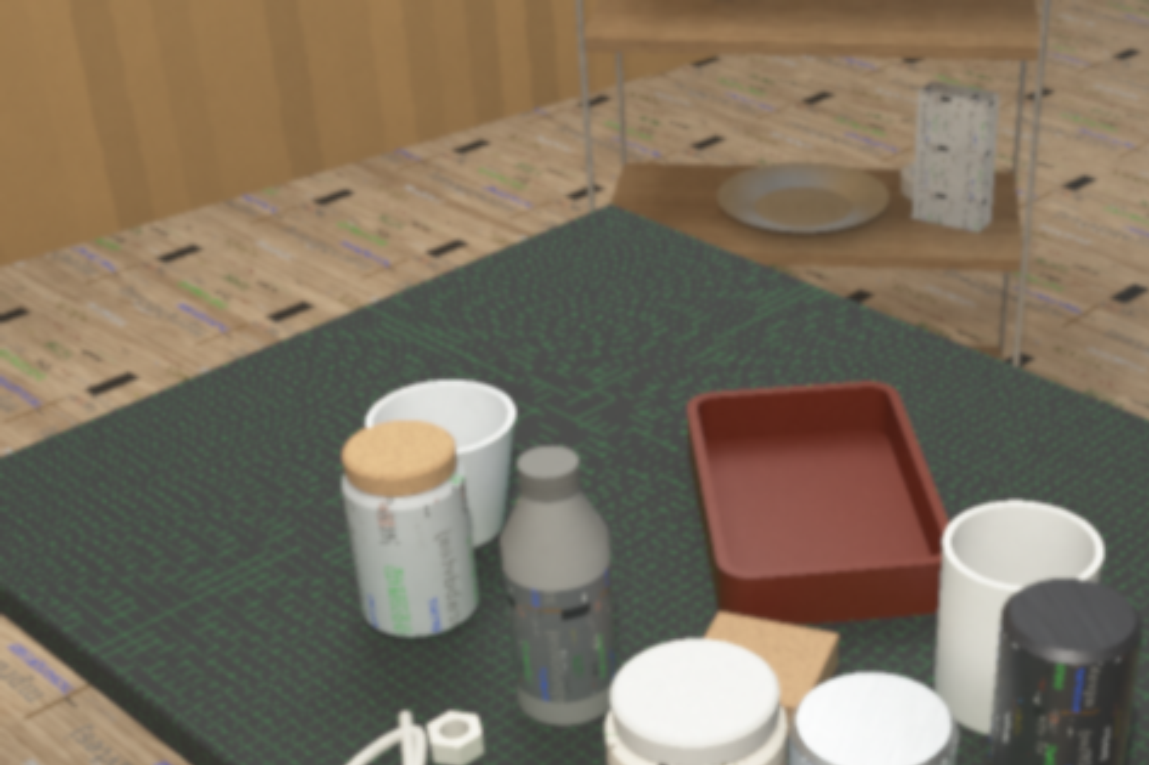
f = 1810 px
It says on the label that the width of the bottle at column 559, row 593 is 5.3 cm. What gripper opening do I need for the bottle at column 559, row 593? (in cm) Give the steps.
Actual span = 5.3 cm (your figure)
Answer: 5.3 cm
